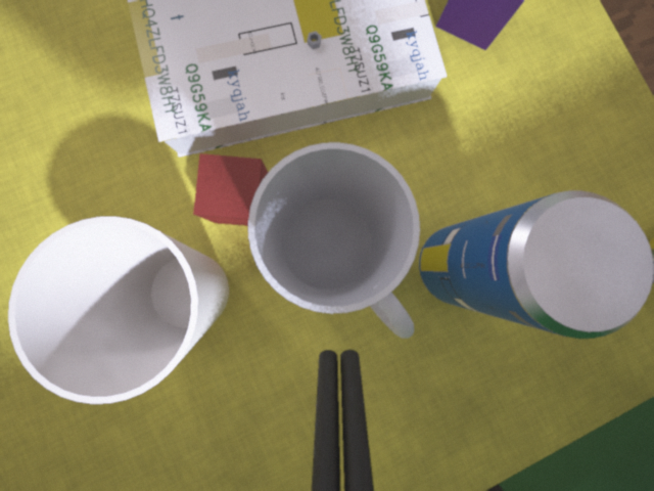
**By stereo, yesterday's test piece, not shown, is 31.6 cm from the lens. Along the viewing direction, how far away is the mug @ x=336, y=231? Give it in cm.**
24.2 cm.

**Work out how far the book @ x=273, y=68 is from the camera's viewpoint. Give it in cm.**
22.2 cm.

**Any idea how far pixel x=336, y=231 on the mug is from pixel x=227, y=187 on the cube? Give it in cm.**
9.1 cm.

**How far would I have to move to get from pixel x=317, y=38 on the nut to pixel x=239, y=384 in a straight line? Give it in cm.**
27.7 cm.

